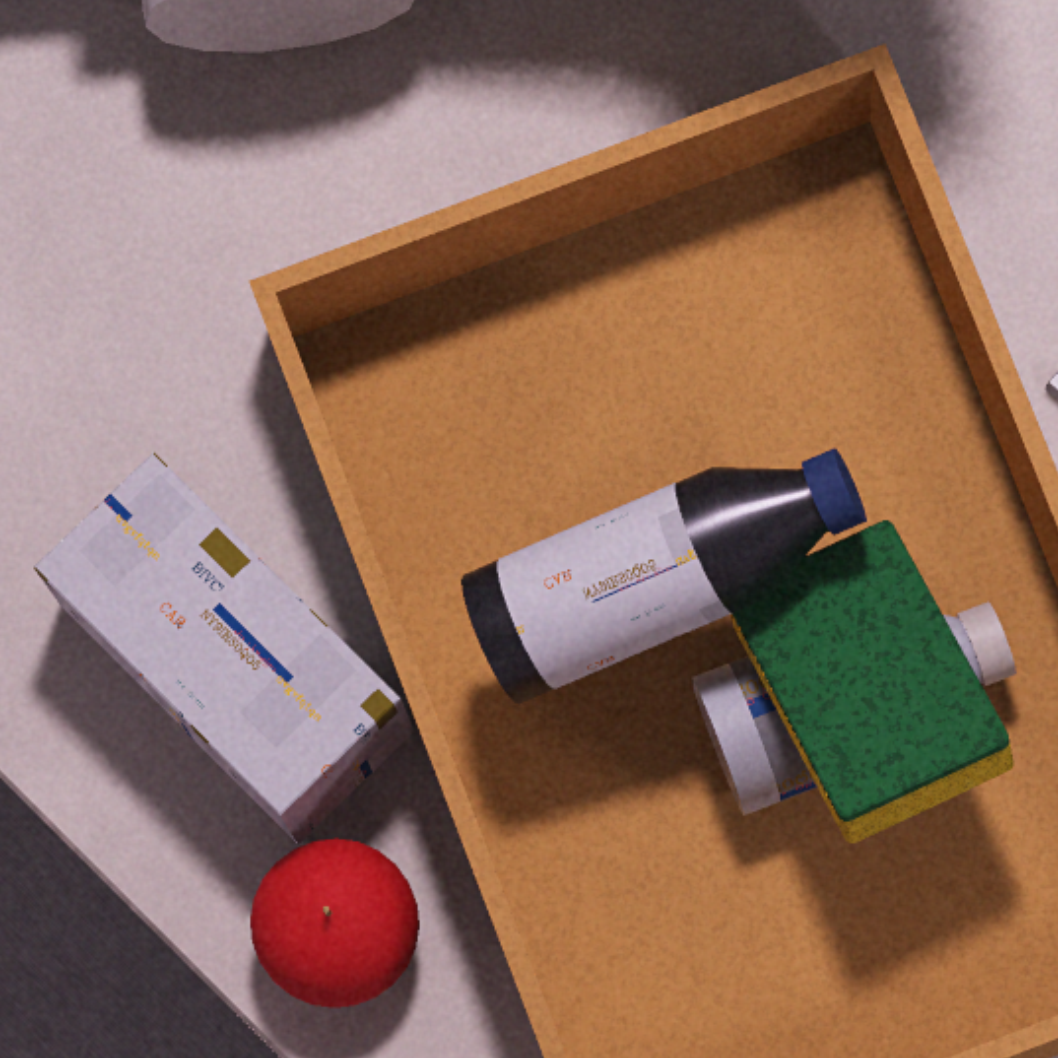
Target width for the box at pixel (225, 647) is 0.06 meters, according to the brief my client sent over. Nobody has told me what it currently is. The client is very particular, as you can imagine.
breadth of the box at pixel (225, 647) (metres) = 0.07
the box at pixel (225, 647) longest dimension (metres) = 0.14
